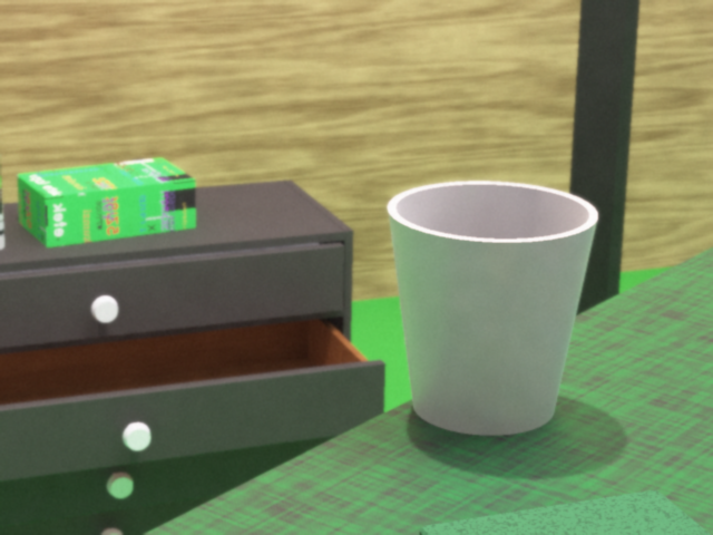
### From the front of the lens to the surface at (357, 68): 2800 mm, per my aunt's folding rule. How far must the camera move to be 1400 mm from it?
1400 mm

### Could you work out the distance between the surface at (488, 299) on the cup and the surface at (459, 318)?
14 mm

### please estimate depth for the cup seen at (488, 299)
638 mm

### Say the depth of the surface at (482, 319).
642 mm

